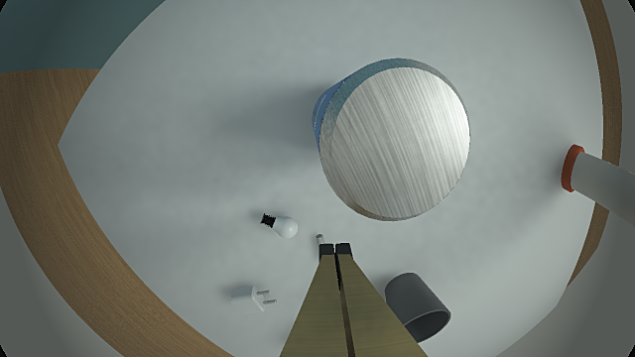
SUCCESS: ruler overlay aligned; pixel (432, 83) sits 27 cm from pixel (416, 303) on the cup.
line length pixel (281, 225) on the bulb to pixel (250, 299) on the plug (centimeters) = 13.7
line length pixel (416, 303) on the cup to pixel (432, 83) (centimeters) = 27
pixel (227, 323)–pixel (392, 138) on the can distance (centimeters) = 43.6
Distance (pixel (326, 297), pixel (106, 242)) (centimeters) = 220
